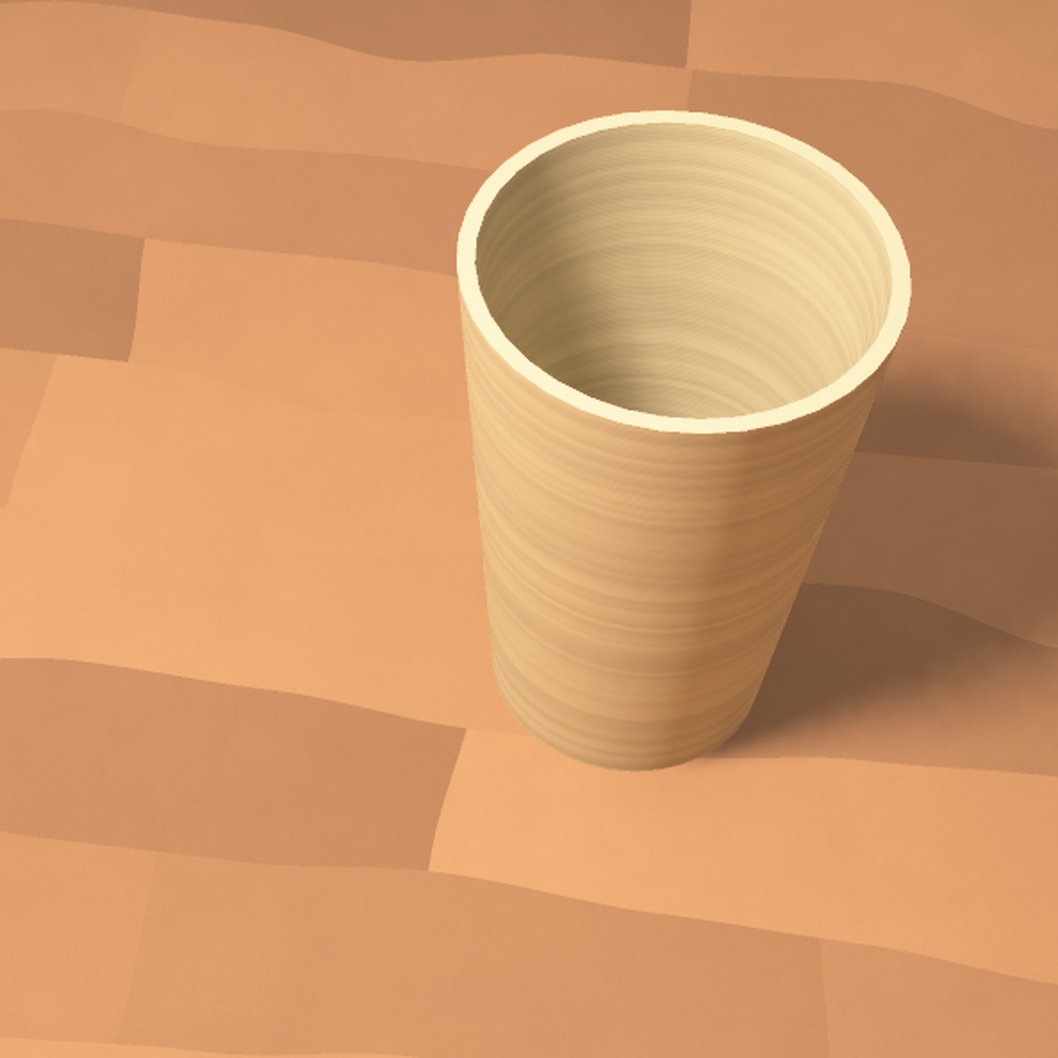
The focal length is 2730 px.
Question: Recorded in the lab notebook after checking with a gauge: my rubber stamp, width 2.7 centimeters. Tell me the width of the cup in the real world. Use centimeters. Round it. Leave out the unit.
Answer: 7

